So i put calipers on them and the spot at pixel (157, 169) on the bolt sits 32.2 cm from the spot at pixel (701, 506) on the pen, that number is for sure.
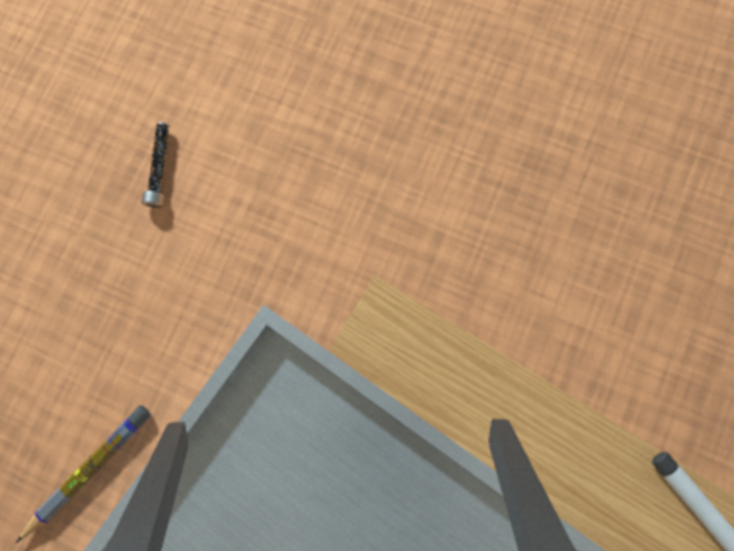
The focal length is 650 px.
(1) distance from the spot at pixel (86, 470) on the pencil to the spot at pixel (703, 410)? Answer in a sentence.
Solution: A string stretched from the spot at pixel (86, 470) on the pencil to the spot at pixel (703, 410) would measure 31.1 cm.
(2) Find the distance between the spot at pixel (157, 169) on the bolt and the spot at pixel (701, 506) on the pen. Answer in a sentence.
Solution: The vector from the spot at pixel (157, 169) on the bolt to the spot at pixel (701, 506) on the pen has a length of 32.2 cm.
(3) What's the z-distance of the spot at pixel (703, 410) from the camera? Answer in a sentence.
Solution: The spot at pixel (703, 410) has a depth from the camera of 33 cm.
